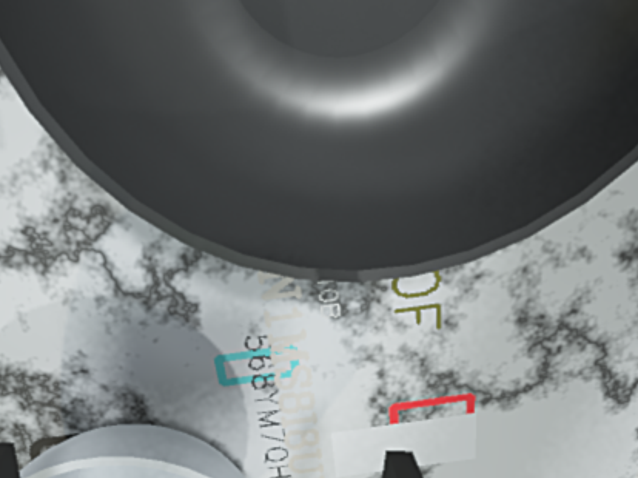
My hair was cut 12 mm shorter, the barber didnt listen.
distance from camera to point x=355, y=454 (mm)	198
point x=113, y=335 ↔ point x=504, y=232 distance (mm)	122
